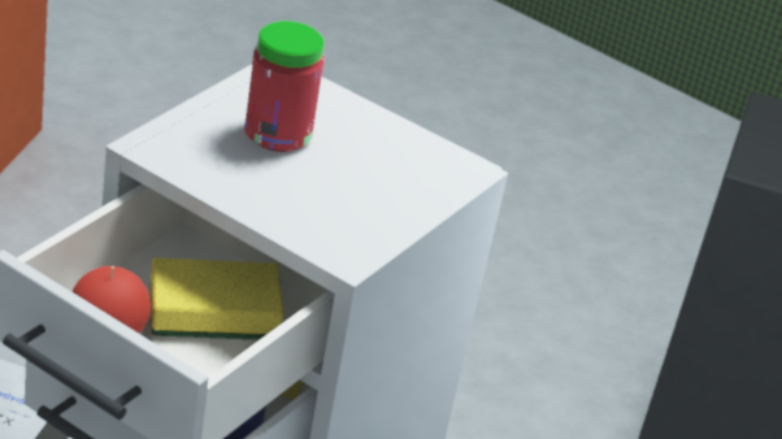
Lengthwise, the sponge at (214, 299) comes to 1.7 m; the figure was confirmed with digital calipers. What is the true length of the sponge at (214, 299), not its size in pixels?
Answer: I think there's been a mix-up: it looks like 0.1 m, not 1.7 m.
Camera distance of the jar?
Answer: ~1.5 m
